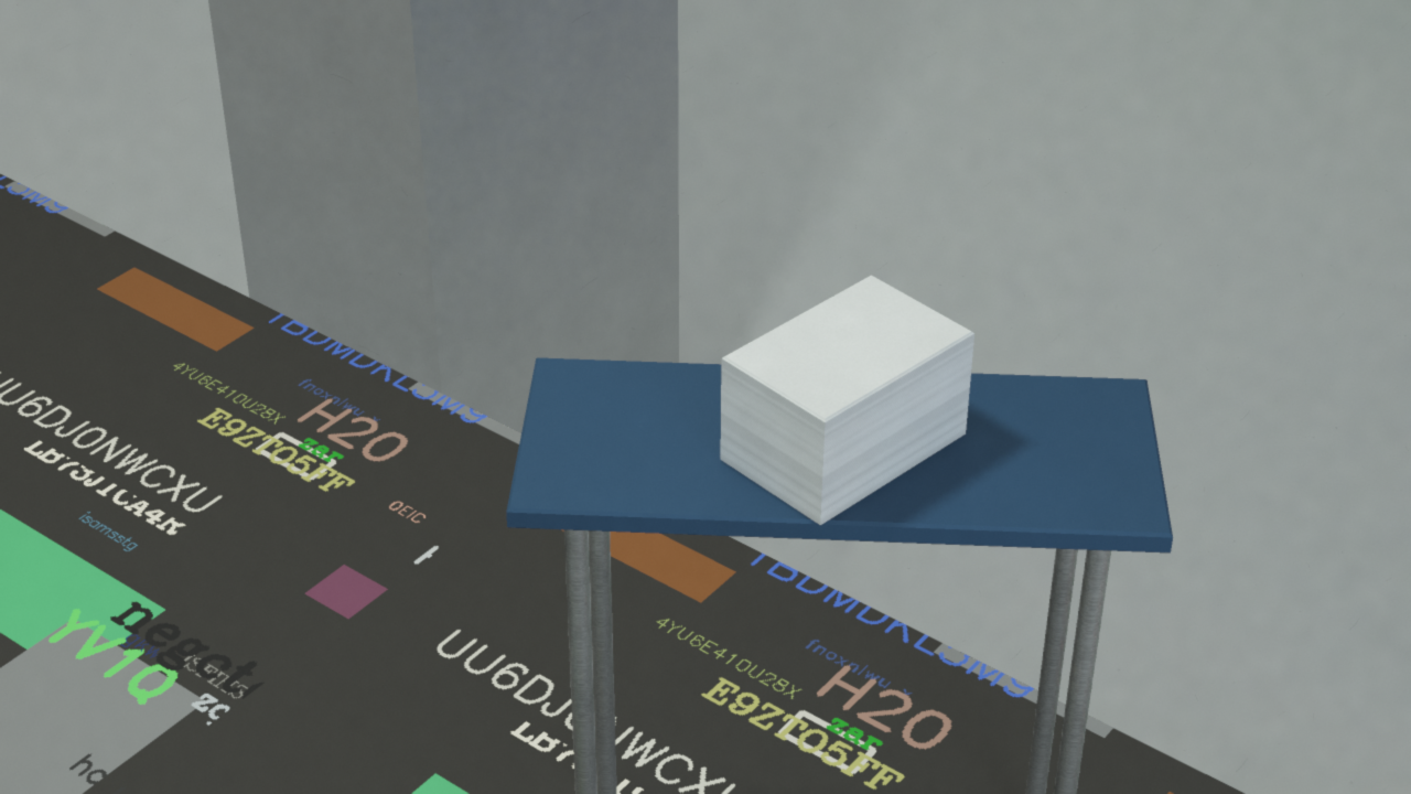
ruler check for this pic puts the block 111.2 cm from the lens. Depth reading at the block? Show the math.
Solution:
Distance from the camera = 111.2 cm (from the question)
No estimate is needed, so the answer is 111.2 cm.
